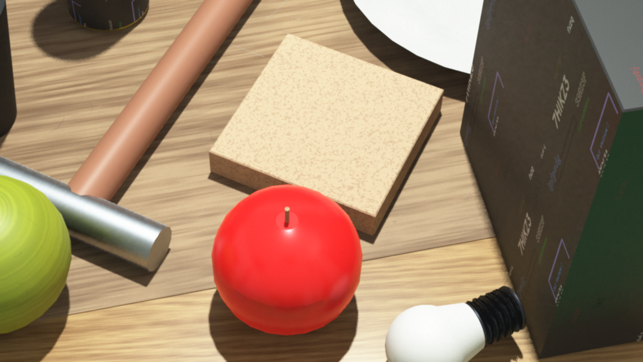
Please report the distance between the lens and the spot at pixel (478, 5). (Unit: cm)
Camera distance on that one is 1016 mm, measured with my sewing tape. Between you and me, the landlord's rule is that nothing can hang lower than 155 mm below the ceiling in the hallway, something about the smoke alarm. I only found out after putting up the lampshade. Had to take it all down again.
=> 101.6 cm
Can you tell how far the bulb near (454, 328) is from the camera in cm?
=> 79 cm
